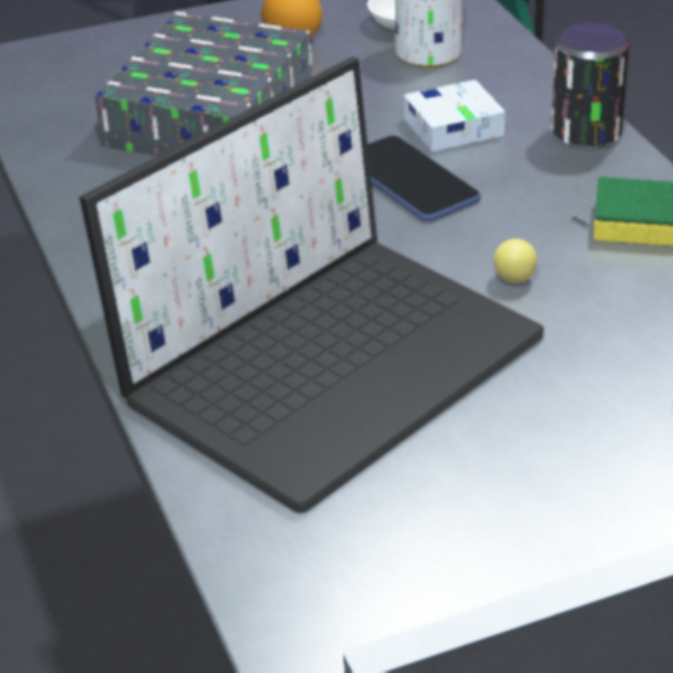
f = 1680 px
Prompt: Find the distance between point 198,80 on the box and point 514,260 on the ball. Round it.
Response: 0.4 m

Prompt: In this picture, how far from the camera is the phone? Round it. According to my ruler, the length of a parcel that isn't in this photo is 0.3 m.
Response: 1.7 m

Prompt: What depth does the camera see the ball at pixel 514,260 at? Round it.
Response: 1.5 m

